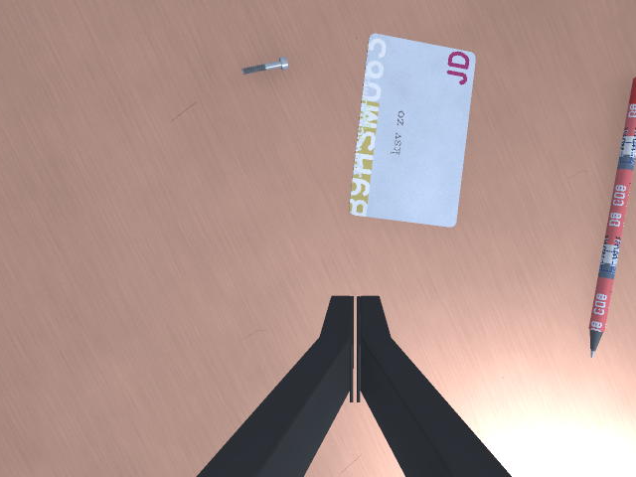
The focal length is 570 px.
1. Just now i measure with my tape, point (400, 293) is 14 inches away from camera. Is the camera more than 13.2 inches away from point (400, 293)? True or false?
True
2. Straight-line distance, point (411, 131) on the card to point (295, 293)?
Around 4.9 inches
